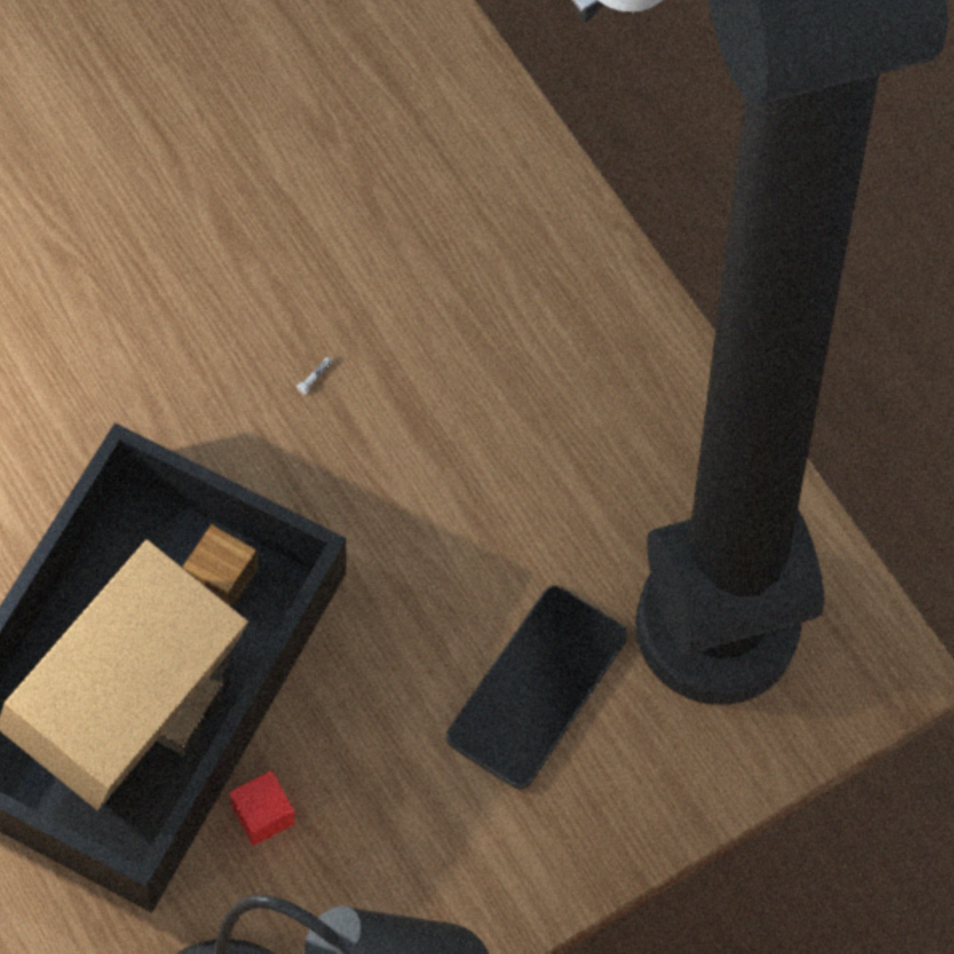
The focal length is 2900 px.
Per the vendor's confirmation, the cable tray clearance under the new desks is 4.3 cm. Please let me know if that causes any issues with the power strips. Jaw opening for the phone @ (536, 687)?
7 cm.
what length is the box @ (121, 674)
17 cm.
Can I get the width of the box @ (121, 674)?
10 cm.
